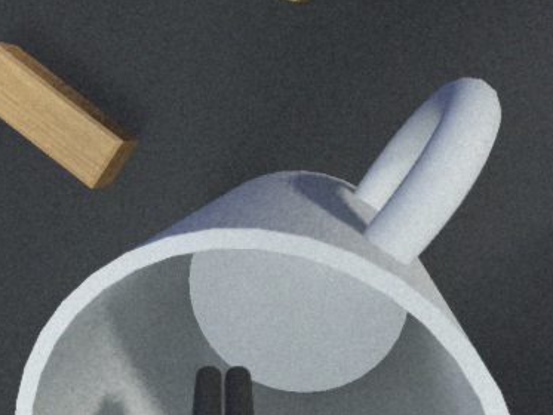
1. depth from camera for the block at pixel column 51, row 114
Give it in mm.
~163 mm
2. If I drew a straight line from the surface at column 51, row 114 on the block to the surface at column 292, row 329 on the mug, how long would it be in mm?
~111 mm
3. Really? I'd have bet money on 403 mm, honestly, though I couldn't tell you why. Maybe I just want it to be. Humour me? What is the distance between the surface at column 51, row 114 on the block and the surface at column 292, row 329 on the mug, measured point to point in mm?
~111 mm
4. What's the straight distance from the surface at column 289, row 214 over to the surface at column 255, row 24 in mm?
~100 mm
